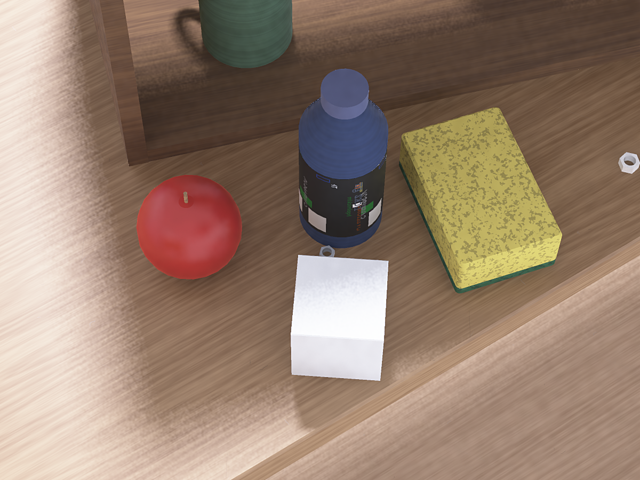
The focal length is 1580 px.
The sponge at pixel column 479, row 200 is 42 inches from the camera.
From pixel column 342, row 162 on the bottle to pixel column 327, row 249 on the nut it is 4.1 inches.
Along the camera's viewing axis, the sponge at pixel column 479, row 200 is 42 inches out.
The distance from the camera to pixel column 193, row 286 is 42.3 inches.
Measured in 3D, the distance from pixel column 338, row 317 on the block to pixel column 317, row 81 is 8.7 inches.
